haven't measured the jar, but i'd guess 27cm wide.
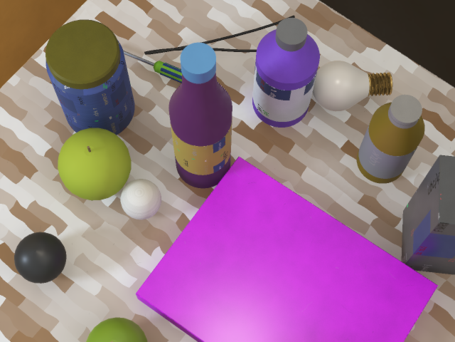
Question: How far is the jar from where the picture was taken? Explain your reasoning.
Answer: Physical span ≈ 7.5 cm
Endpoints: (53, 86), (127, 70)
Apparent span = sqrt((127 - 53)^2 + (86 - 70)^2) = 76 px
Focal length ≈ 810 px
Depth = focal length * physical span / apparent span = 810 * 7.5 / 76 = 79.9 cm
